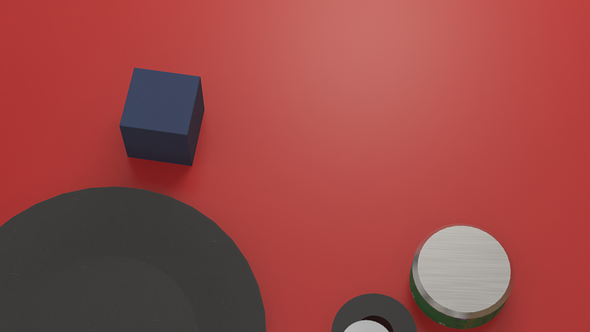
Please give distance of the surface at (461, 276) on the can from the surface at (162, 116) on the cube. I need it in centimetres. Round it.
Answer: approx. 29 cm
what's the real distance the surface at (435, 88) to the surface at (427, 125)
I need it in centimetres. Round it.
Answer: approx. 4 cm
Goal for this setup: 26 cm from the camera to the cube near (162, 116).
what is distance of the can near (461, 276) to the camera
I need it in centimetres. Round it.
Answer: approx. 94 cm
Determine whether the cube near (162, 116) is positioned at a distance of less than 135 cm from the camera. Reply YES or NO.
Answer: YES
